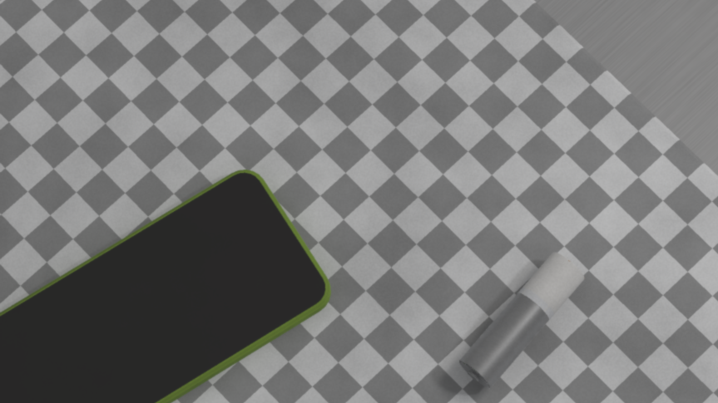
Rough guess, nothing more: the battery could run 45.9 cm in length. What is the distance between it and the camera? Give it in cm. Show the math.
Real size ≈ 6.7 cm
Edge pixels: (471, 377), (571, 262)
Apparent size = √((571 − 471)² + (377 − 262)²) = 152 px
Focal length ≈ 2510 px
Distance from the camera = focal length × real size / apparent size = 2510 × 6.7 / 152 = 110.6 cm
